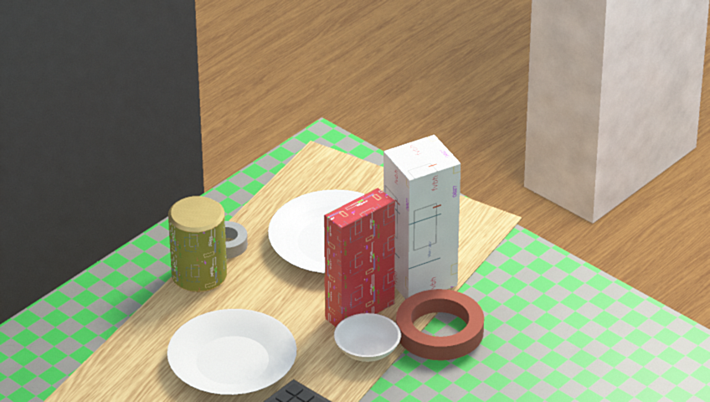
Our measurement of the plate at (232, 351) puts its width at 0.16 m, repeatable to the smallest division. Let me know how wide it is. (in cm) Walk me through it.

True size ≈ 16.0 cm, as given
So the width is 16.0 cm.
